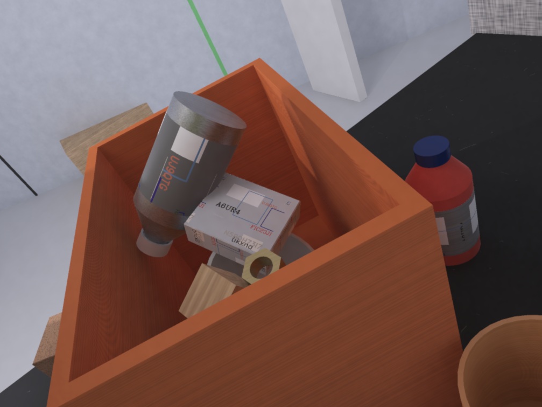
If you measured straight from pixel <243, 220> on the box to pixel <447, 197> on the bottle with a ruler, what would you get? 18.2 centimetres
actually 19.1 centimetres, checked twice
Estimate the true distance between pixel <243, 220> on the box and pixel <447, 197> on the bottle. 19.1 centimetres
